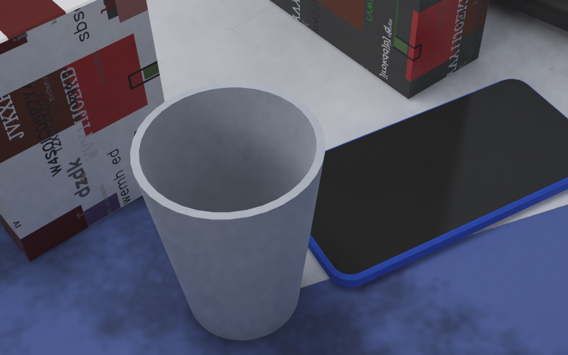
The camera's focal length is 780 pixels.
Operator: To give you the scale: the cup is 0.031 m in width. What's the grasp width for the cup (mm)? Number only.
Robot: 31
